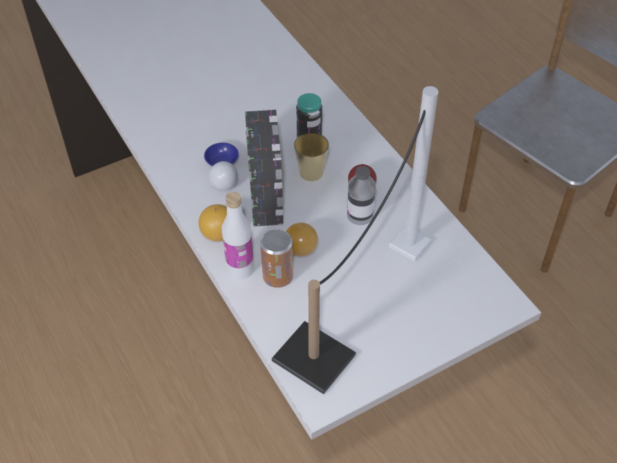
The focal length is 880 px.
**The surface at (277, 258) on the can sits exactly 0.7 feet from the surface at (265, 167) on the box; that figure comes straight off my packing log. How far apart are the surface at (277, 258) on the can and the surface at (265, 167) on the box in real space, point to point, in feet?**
0.7 feet

